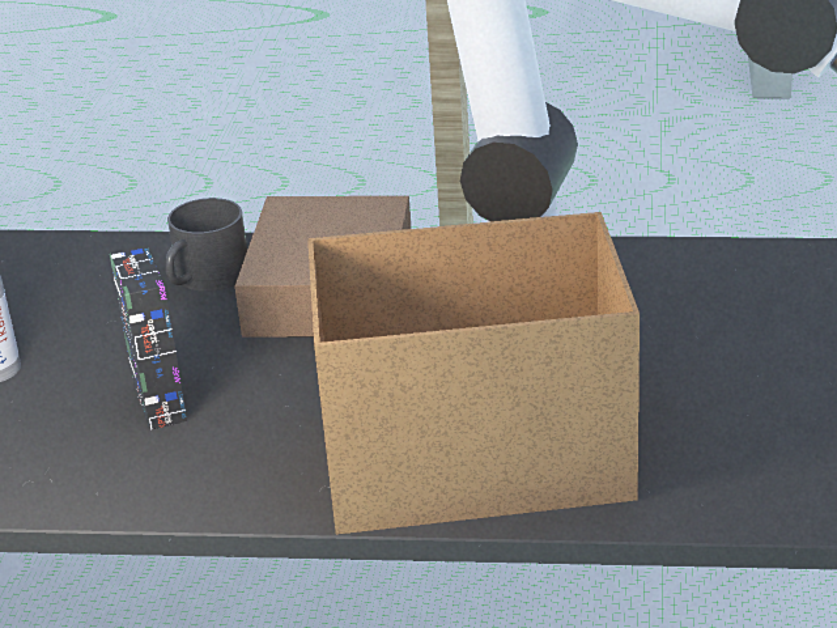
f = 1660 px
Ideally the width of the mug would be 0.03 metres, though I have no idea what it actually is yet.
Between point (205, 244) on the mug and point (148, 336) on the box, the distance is 0.28 metres.
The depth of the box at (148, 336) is 1.72 metres.
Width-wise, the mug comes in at 0.09 metres.
